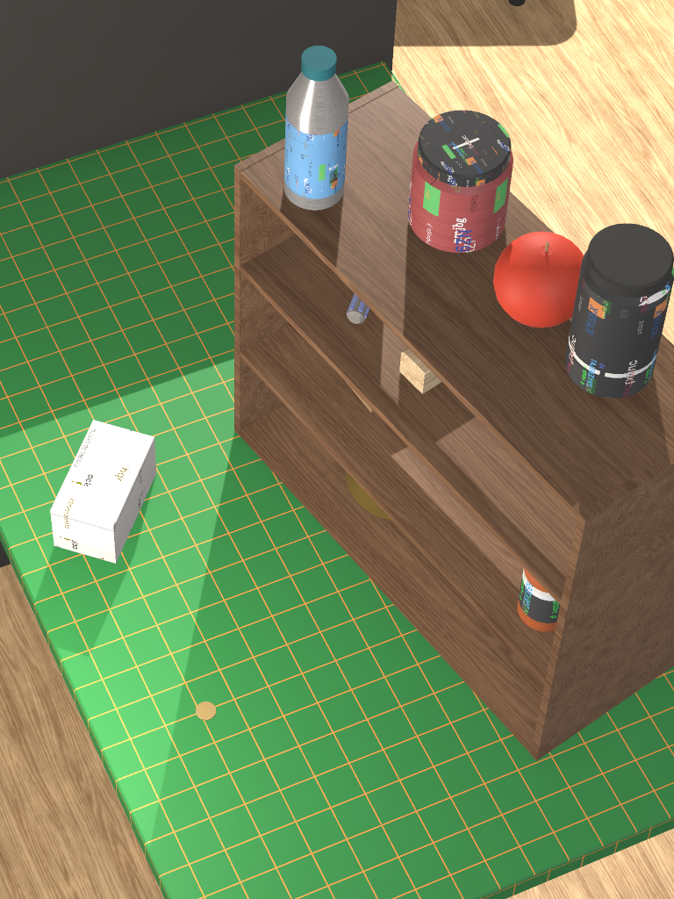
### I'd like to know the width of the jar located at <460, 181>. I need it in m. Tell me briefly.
0.09 m, roughly.

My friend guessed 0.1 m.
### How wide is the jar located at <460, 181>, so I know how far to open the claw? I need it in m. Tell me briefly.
About 0.09 m across.

